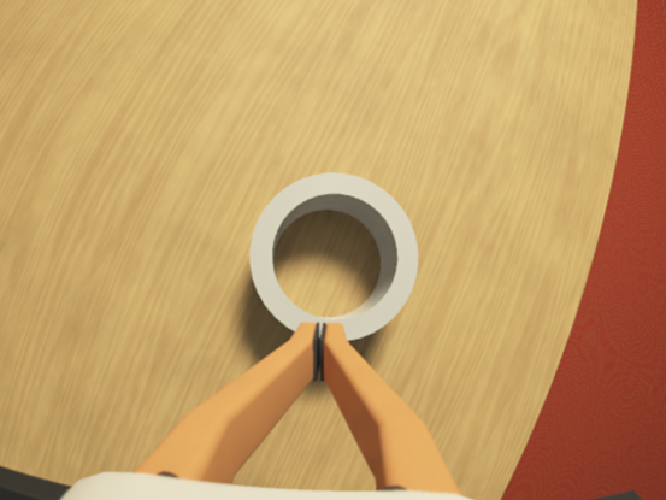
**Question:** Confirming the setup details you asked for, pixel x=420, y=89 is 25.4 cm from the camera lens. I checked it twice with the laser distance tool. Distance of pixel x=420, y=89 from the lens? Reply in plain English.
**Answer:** The stated value is 25.4 cm.

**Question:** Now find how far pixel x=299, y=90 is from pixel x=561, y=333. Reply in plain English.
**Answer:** 21.1 cm

